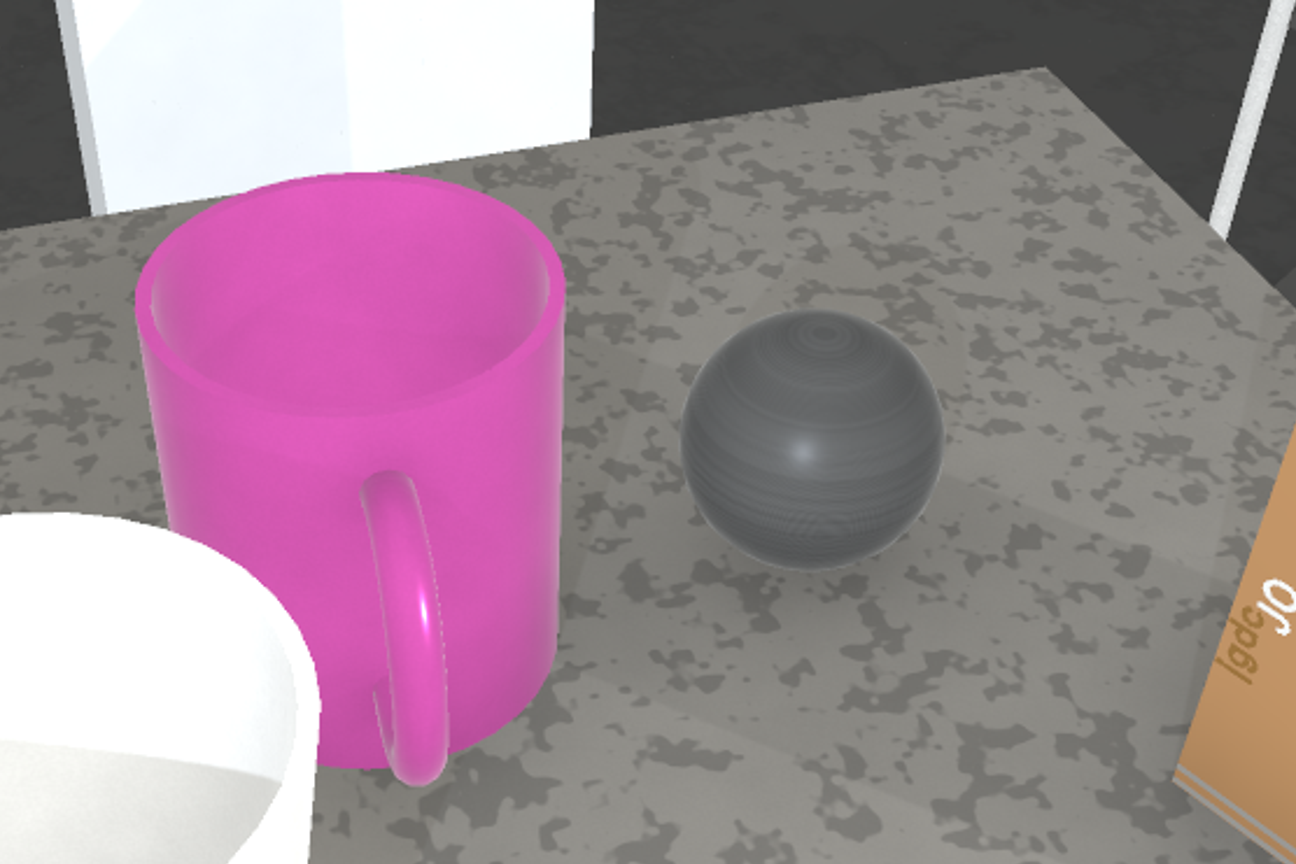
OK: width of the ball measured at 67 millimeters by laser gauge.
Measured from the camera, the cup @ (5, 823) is 384 millimeters away.
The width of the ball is 67 millimeters.
